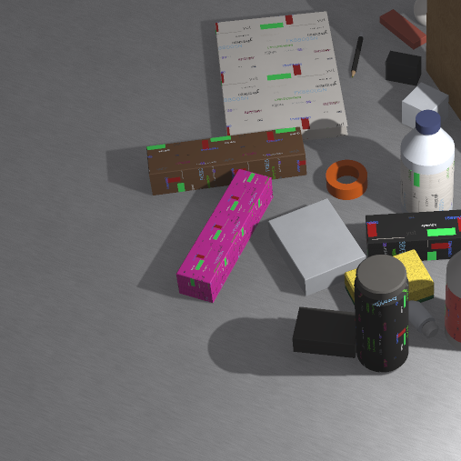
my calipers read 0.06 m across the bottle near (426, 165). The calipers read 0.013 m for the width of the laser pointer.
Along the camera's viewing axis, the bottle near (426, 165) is 1.73 m out.
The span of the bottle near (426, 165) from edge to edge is 0.06 m.
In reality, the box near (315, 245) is 0.08 m wide.
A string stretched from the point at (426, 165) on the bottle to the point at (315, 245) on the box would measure 0.16 m.
